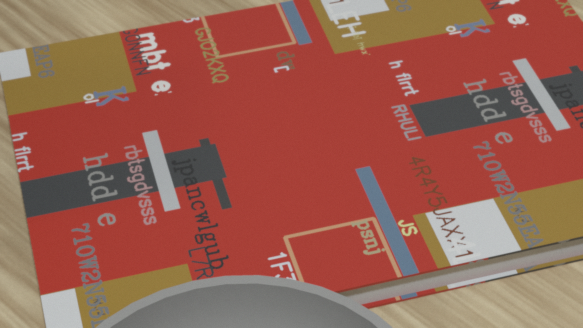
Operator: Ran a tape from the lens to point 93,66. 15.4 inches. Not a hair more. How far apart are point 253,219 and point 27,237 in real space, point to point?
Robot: 2.5 inches
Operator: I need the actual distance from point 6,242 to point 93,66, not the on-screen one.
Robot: 2.6 inches
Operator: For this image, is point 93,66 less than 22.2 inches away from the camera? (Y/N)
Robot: Y
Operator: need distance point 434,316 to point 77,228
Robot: 3.8 inches
